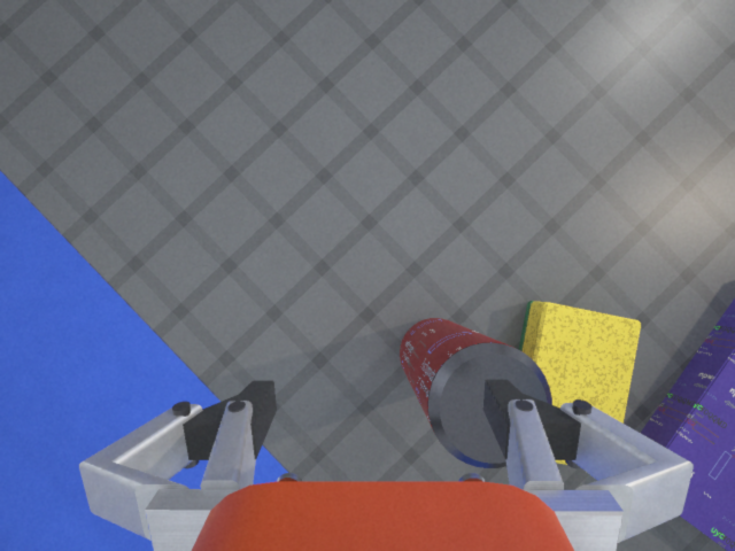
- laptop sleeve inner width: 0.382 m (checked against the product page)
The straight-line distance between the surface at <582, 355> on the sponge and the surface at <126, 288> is 0.333 m.
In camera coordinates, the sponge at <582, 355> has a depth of 0.267 m.
